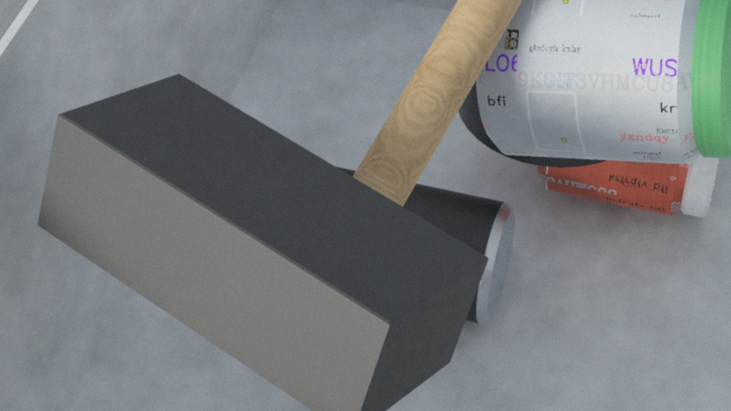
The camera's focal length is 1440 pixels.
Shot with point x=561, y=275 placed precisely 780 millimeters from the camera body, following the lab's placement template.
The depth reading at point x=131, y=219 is 556 millimeters.
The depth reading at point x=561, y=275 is 780 millimeters.
